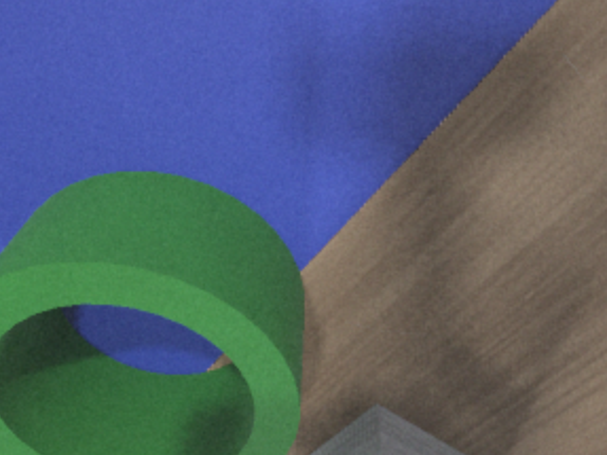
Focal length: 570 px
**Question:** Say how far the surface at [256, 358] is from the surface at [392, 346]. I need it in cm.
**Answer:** 7.7

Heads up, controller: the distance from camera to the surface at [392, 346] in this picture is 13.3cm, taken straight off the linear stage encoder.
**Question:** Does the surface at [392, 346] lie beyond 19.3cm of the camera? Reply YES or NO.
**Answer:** NO

